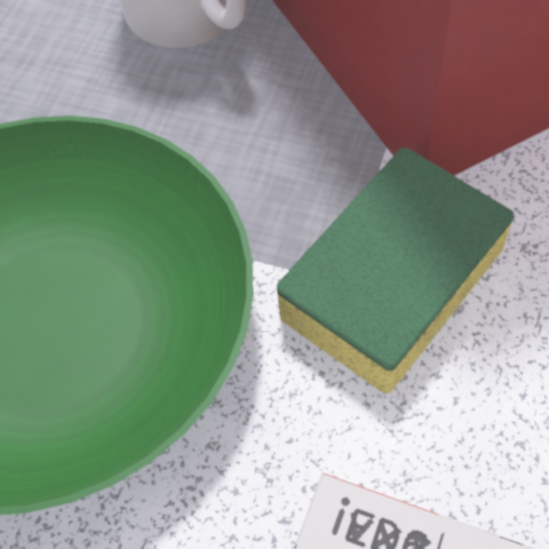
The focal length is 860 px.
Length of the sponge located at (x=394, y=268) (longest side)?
Along its longest axis, the sponge located at (x=394, y=268) measures 10.3 cm.
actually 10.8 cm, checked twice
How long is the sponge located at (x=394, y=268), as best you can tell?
The overall length of the sponge located at (x=394, y=268) works out to 10.8 cm.
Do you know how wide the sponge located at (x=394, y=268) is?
The sponge located at (x=394, y=268) has a width of 7.1 cm.
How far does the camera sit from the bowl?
The bowl sits 42.7 cm from the camera.
